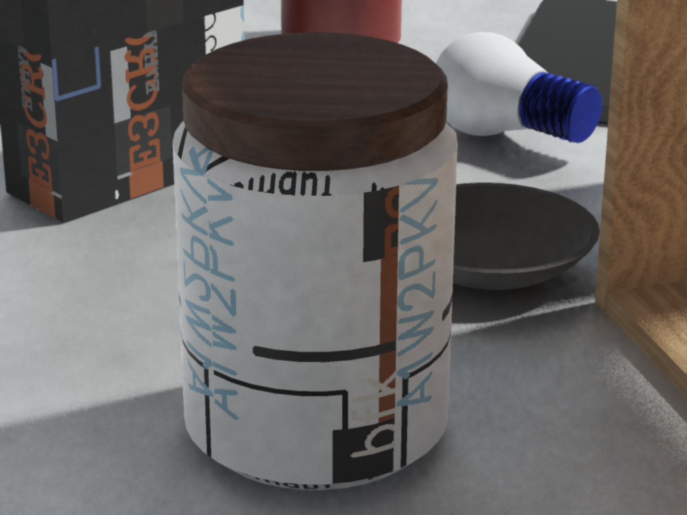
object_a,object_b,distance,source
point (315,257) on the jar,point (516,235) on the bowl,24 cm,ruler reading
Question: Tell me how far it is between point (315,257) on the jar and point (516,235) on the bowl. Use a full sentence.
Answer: Taking depth into account, point (315,257) on the jar and point (516,235) on the bowl are 24 cm apart.

